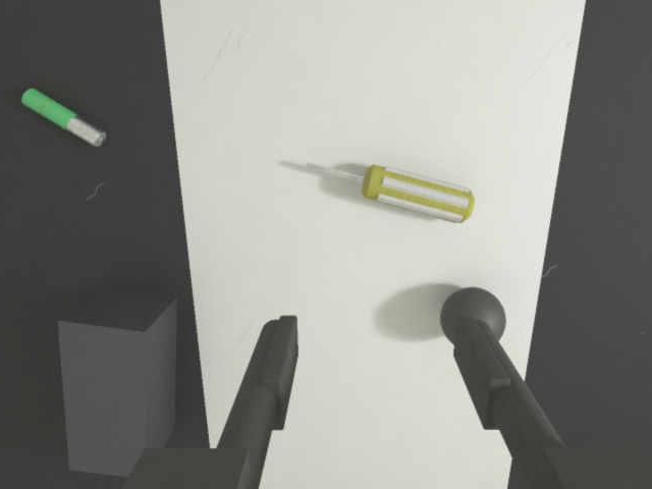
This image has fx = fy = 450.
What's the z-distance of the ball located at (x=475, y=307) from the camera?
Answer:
Roughly 25.7cm.
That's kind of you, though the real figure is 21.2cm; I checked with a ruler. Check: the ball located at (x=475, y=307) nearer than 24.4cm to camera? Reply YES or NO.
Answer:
YES
